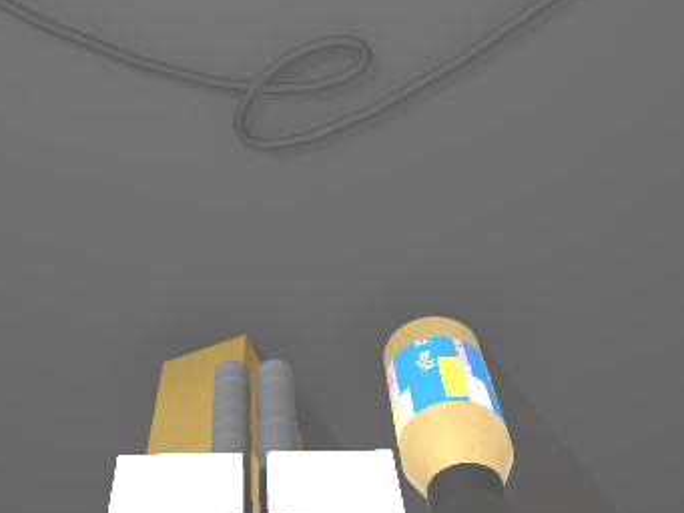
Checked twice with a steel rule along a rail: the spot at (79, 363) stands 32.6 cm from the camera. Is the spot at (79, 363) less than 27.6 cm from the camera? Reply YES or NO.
NO
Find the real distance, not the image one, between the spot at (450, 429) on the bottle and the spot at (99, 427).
about 14.8 cm
